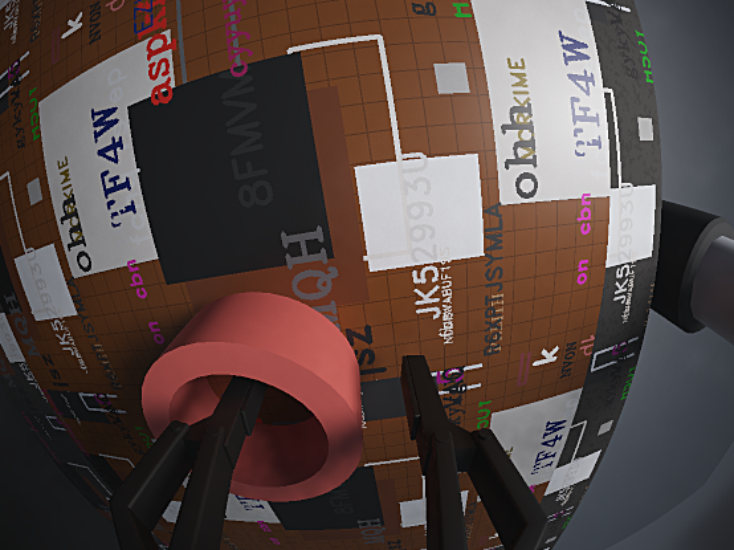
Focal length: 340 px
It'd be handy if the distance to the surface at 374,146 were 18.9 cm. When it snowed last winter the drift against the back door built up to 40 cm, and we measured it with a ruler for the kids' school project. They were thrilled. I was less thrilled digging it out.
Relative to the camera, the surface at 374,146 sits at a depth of 13.8 cm.
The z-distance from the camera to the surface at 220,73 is 12.2 cm.
